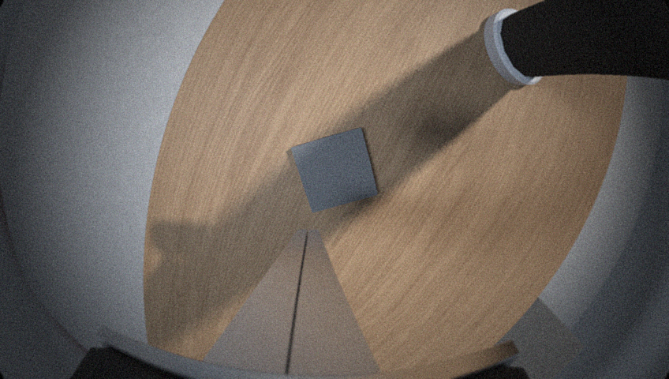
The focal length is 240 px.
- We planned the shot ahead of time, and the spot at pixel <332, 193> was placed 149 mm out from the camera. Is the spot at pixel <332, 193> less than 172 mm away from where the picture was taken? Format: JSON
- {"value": true}
